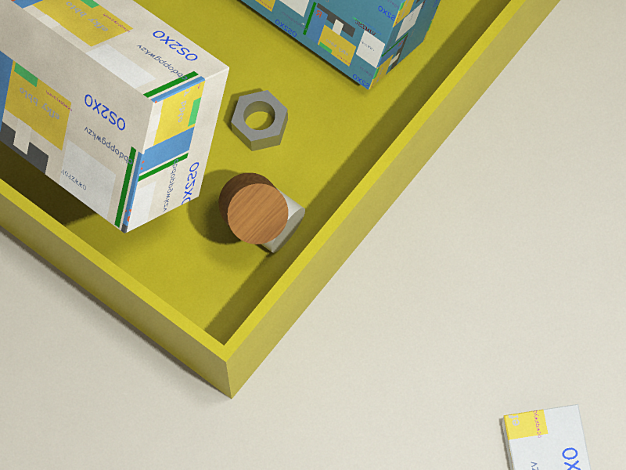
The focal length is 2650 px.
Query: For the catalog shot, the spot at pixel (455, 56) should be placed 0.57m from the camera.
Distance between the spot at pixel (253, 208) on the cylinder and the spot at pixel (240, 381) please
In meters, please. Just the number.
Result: 0.11
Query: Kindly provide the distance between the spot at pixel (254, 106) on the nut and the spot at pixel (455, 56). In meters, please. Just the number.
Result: 0.14
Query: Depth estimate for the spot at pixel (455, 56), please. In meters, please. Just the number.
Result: 1.72
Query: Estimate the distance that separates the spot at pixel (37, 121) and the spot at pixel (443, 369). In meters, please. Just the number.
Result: 0.3
